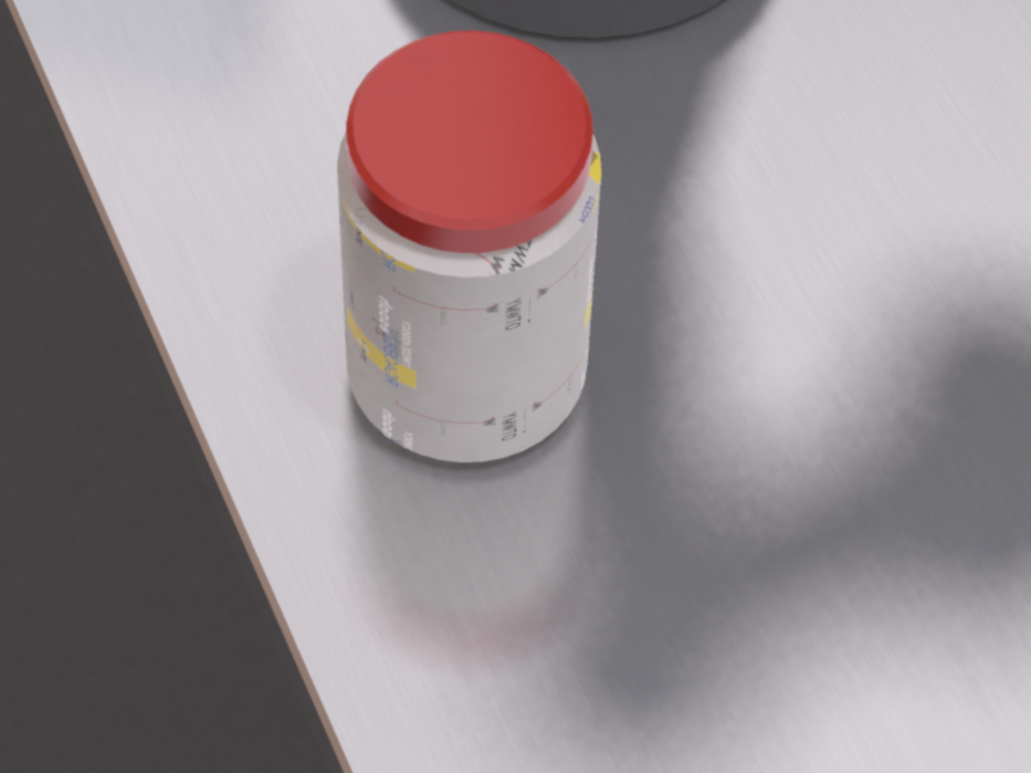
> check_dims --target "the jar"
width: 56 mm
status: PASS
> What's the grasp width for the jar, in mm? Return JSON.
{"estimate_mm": 56}
